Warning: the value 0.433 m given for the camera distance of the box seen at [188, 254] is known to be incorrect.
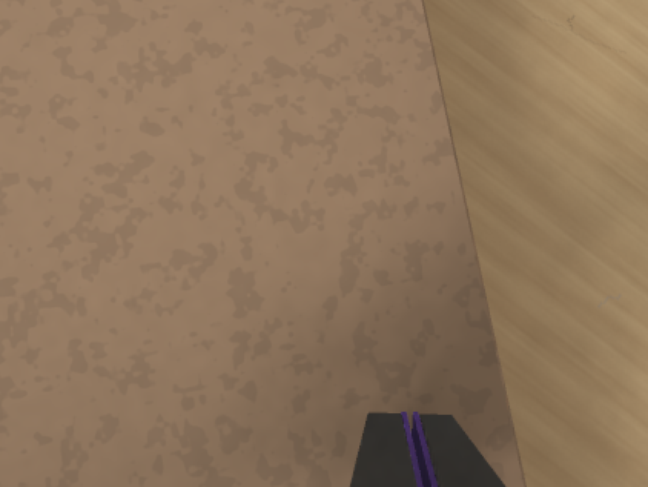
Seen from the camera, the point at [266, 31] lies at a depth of 0.091 m.
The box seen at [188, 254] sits 0.083 m from the camera.
